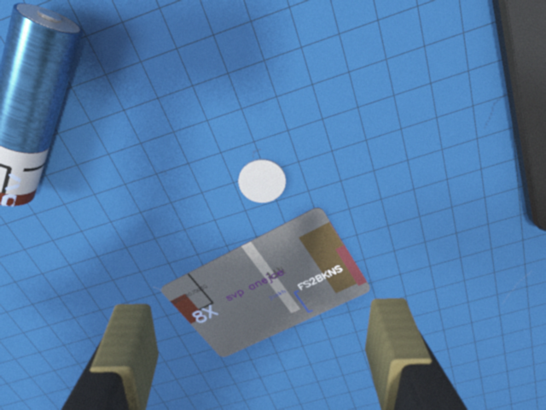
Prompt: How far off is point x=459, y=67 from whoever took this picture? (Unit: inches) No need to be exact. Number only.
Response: 7

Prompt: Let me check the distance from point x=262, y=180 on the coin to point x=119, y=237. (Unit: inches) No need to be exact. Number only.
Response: 3

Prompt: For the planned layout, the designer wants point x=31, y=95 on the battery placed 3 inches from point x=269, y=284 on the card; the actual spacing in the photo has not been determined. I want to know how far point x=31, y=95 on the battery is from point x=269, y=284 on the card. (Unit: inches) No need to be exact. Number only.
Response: 5

